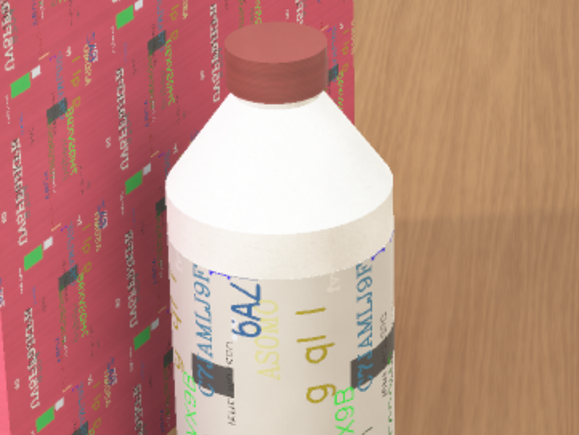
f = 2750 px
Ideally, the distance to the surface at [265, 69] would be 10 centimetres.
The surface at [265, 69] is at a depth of 79 centimetres.
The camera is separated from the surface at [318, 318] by 81 centimetres.
